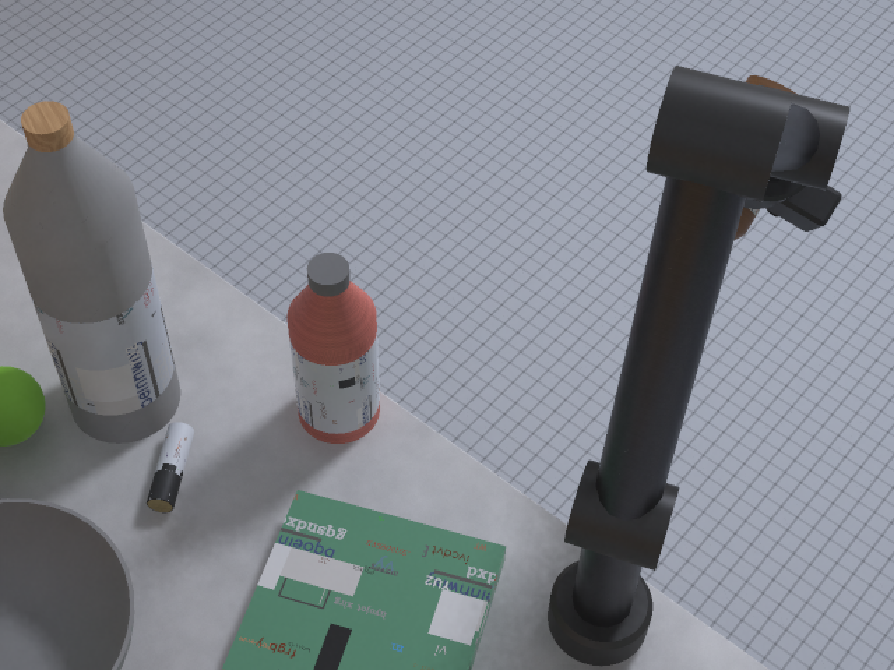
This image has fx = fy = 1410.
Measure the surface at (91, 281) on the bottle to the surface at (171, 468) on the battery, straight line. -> 0.185 m
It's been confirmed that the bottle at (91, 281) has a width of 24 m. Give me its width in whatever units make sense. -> It looks closer to 0.084 m, so I'd double-check that 24 m.
